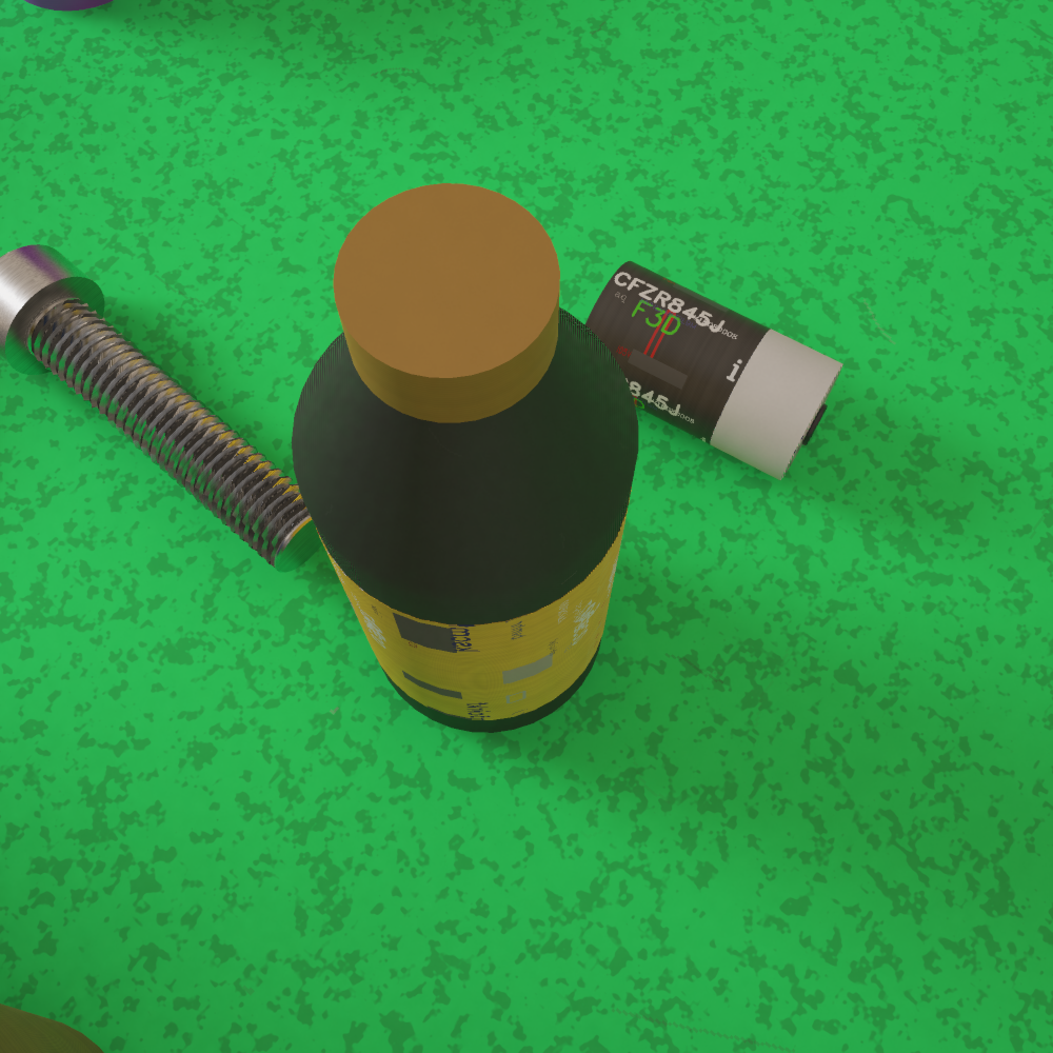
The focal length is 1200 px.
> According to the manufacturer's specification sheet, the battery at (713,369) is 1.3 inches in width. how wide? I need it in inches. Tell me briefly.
1.3 inches wide.
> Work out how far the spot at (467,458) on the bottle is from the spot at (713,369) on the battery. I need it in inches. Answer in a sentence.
It comes to 5.5 inches.
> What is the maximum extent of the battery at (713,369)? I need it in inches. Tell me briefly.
2.5 inches end to end.
